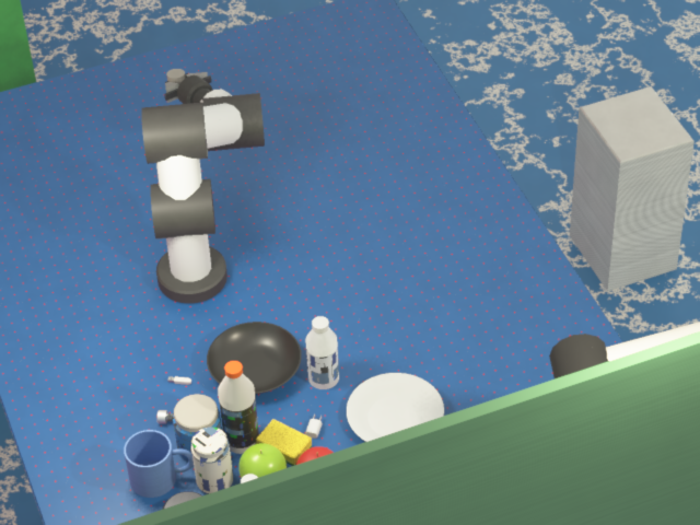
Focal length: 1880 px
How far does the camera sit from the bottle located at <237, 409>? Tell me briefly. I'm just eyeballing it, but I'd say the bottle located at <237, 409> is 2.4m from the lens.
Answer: In camera coordinates, the bottle located at <237, 409> has a depth of 3.29m.
